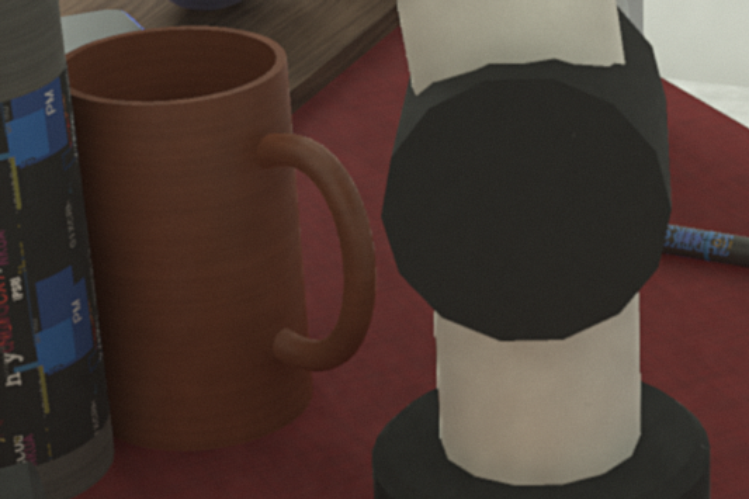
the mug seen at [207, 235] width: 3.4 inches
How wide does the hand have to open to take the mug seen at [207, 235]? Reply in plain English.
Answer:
The mug seen at [207, 235] has a width of 3.4 inches.
